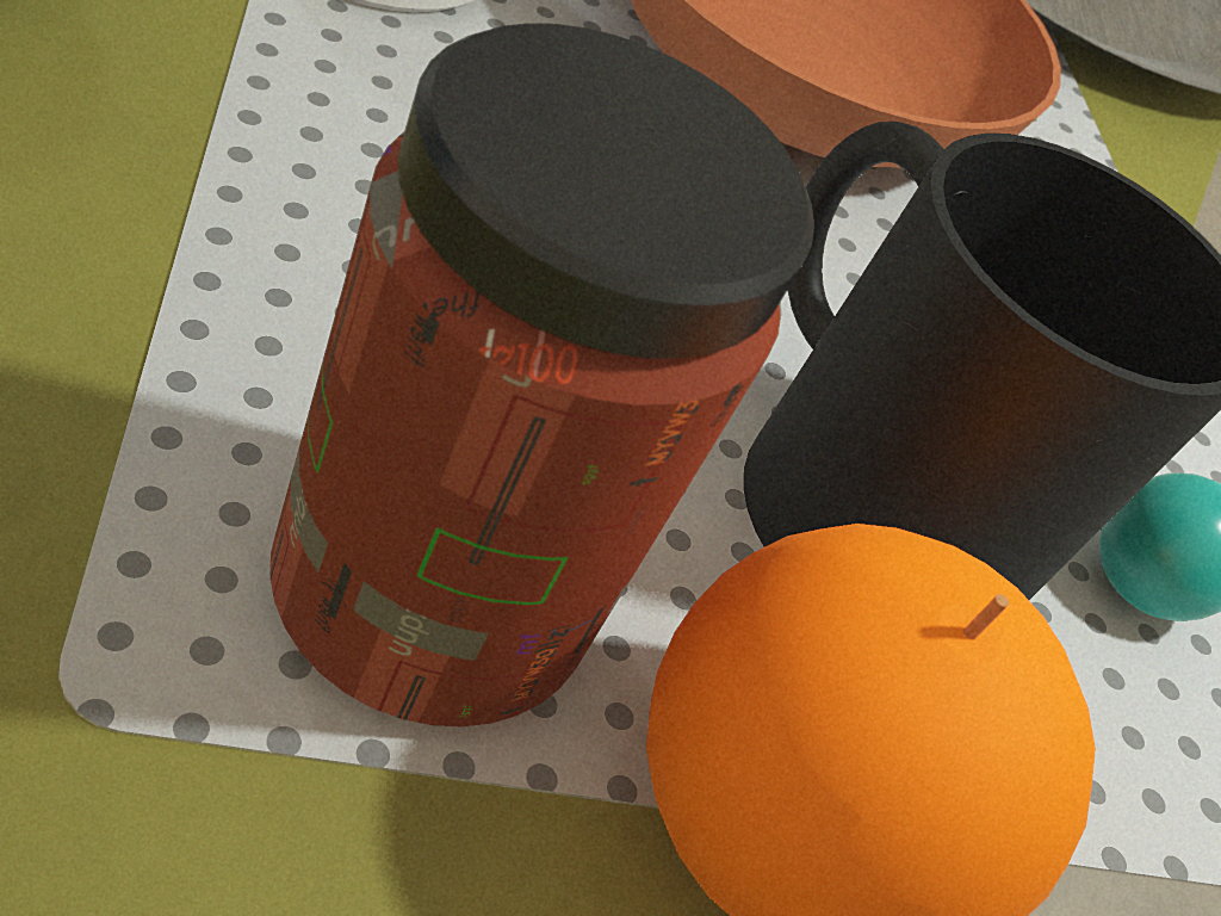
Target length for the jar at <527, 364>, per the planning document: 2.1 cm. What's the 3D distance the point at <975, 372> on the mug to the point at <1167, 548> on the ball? 10.6 cm
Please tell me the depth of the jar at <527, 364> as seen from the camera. 19.1 cm
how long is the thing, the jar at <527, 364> 13.2 cm
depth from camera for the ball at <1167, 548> 34 cm
